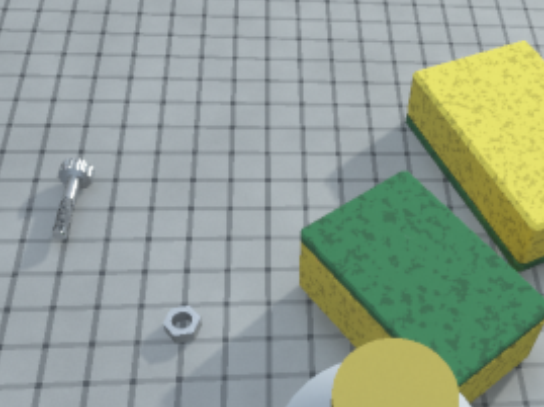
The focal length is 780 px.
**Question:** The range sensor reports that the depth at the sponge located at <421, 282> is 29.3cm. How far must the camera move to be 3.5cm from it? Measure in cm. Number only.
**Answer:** 25.8

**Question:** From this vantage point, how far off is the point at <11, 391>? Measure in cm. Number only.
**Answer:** 31.4

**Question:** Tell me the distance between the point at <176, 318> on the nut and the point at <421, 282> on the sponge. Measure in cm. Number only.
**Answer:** 10.3

